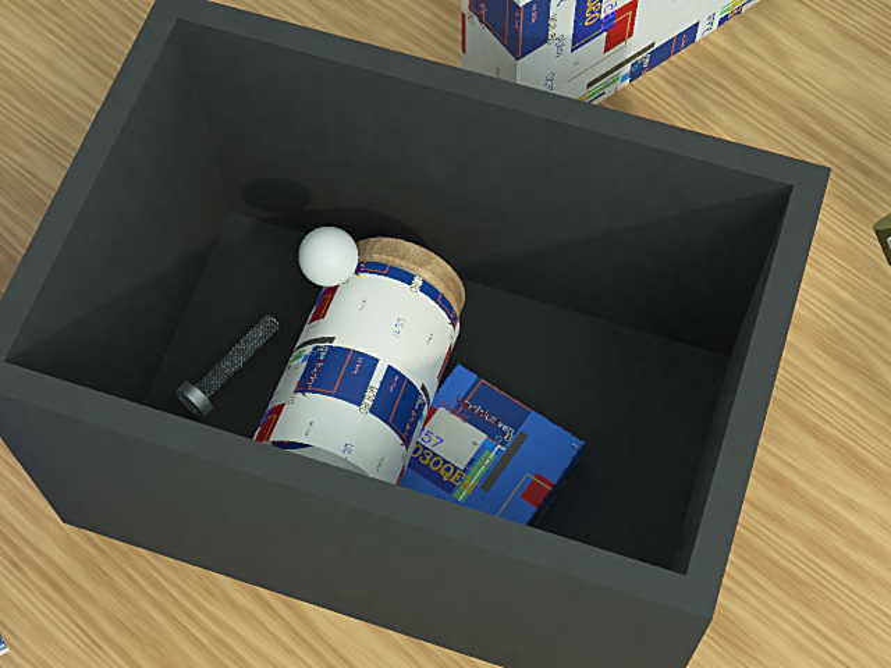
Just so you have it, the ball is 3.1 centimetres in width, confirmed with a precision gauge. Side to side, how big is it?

3.1 centimetres wide.

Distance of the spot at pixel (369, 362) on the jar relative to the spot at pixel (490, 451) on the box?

Straight line: 9.6 centimetres.

